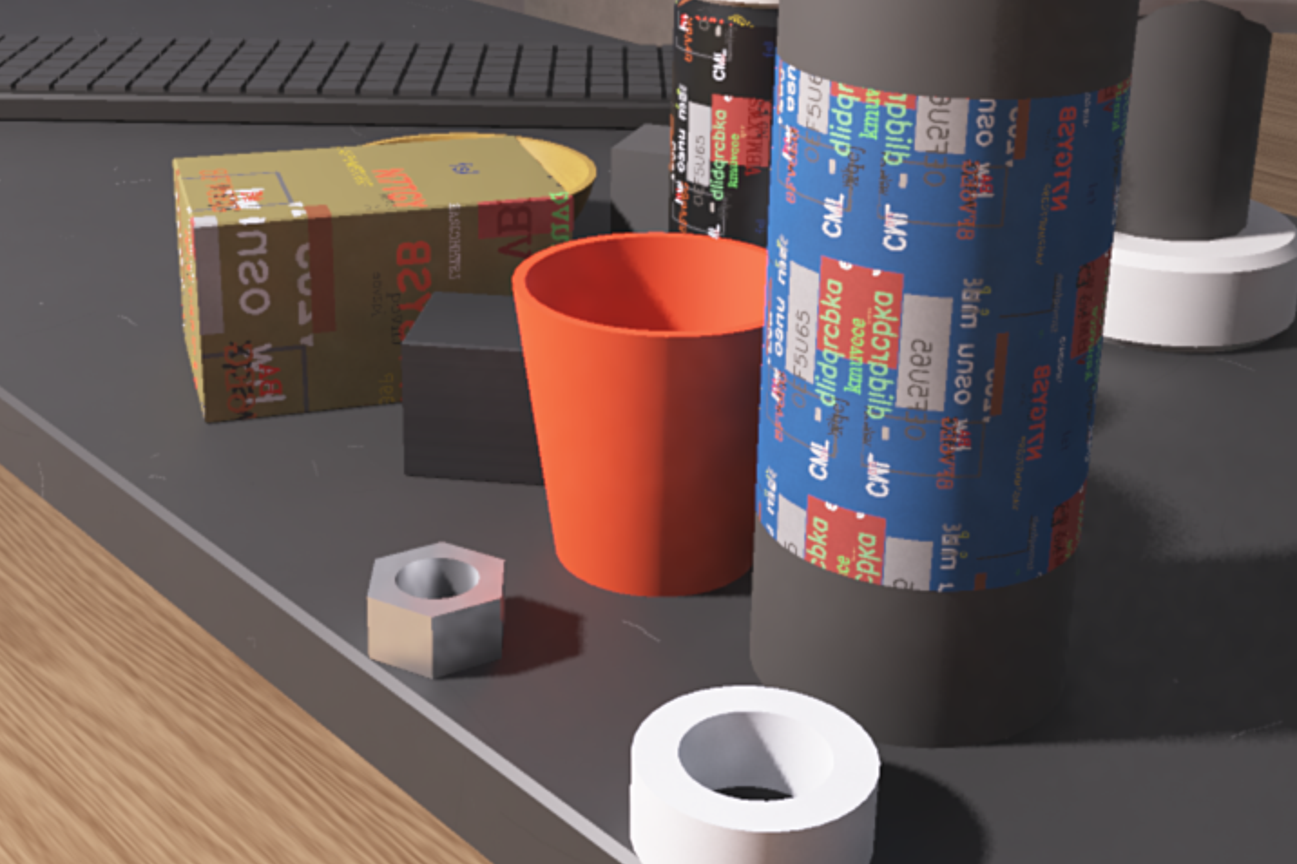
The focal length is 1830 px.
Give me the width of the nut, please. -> 3.2 centimeters.
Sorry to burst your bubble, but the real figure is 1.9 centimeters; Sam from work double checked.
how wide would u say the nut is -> 1.9 centimeters.
